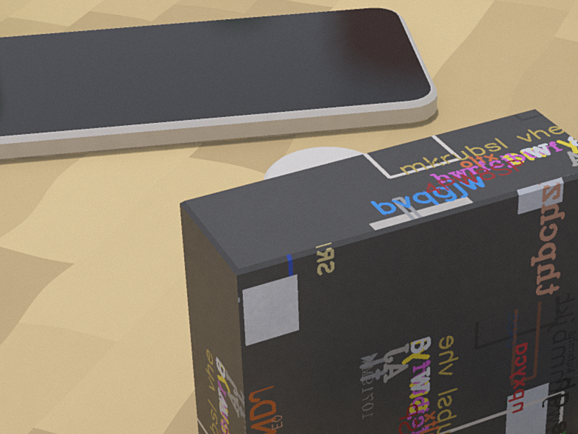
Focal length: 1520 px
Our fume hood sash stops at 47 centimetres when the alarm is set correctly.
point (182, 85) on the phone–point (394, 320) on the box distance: 20 centimetres
